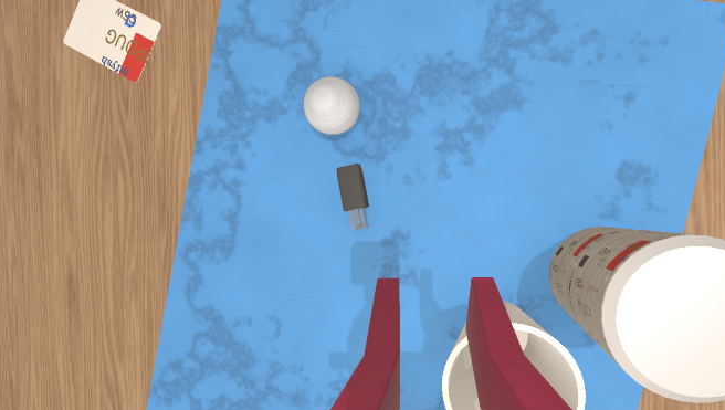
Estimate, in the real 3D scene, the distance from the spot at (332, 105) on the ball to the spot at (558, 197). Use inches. 7
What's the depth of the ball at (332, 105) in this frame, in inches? 11
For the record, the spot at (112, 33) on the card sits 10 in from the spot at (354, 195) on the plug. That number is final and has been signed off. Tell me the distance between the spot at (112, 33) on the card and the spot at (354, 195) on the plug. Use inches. 10
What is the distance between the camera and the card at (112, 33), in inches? 14
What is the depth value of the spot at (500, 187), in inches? 11
